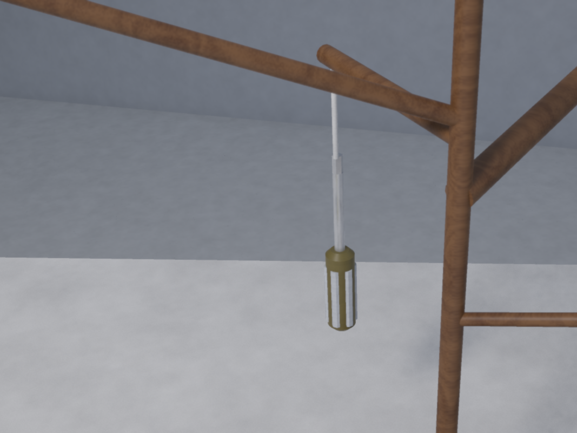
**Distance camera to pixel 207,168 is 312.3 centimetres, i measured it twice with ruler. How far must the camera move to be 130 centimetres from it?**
It works out to 182.3 centimetres.

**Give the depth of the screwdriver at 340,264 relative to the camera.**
The camera is 45.8 centimetres from the screwdriver at 340,264.

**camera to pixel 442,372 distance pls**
The camera is 38 centimetres from pixel 442,372.

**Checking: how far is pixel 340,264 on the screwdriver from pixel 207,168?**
Straight line: 269.7 centimetres.

